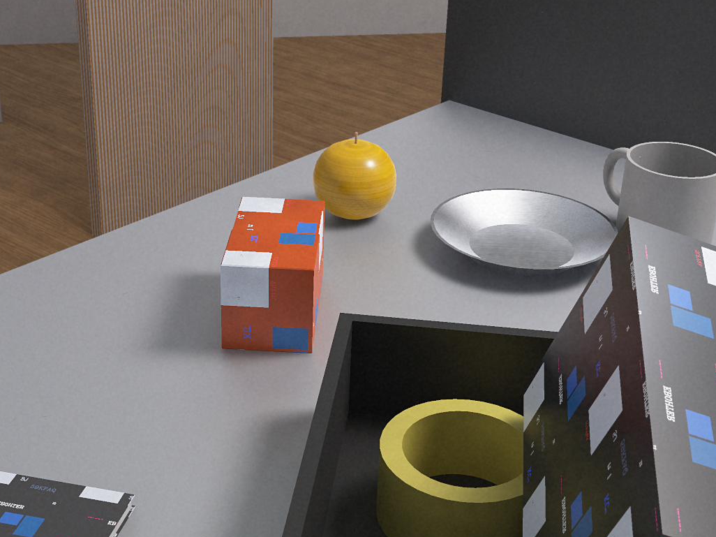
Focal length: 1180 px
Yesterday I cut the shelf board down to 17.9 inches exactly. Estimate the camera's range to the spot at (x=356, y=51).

161.5 inches

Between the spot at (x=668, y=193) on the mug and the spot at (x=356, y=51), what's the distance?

125.1 inches

